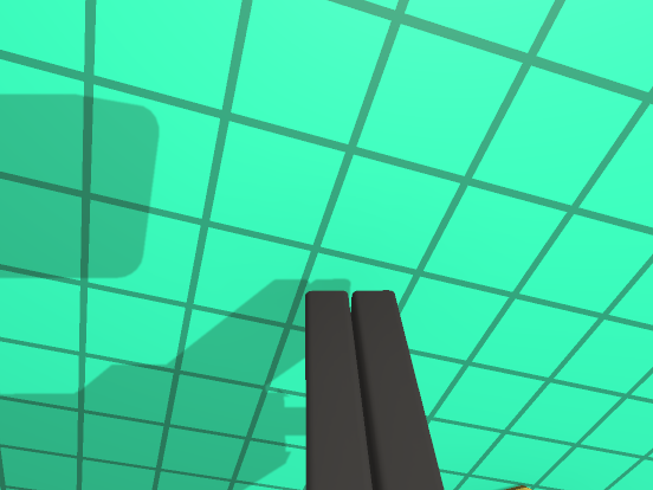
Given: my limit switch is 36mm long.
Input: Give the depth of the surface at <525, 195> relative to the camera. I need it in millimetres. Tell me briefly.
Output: Somewhere near 110mm.
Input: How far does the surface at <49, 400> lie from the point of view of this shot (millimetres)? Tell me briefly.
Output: About 148mm from the camera.
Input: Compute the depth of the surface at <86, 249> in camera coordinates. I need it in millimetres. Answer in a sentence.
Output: It's roughly 115mm from the lens.
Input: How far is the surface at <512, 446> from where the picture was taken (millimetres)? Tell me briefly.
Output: 167mm, roughly.
